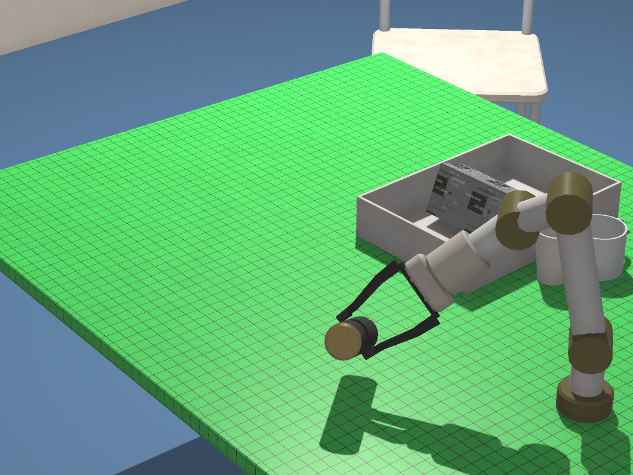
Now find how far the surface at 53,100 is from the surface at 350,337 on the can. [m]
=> 2.93 m
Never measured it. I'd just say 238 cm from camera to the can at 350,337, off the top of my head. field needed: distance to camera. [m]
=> 2.18 m
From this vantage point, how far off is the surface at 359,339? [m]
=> 2.18 m
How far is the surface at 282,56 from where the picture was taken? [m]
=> 5.24 m
